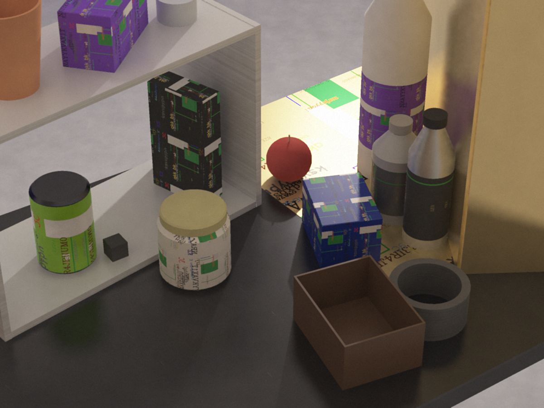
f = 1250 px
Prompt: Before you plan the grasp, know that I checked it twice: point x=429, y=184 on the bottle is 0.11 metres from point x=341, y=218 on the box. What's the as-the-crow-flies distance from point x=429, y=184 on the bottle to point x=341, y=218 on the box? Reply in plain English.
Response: Straight line: 0.11 metres.

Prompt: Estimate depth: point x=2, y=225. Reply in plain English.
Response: The depth is 1.55 metres.

